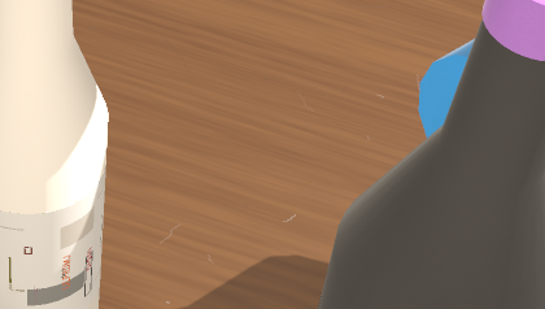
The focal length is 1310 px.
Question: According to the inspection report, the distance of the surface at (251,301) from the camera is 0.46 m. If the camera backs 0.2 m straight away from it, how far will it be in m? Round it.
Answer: That would be 0.66 m.

